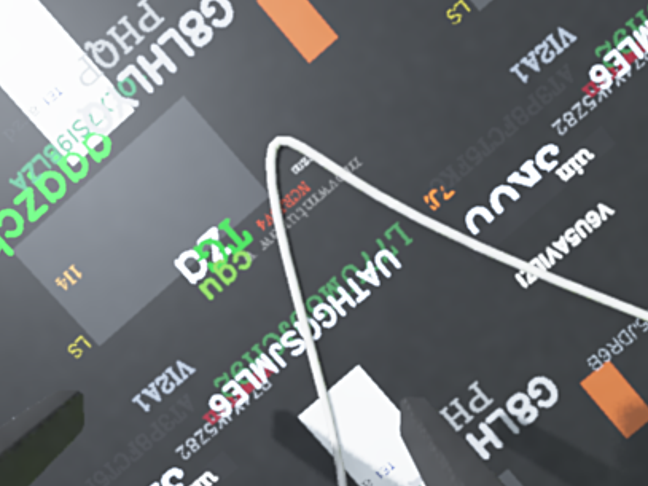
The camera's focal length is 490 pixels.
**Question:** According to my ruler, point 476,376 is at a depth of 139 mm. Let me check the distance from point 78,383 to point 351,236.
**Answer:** 88 mm

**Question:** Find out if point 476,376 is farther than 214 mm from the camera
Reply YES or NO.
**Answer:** NO

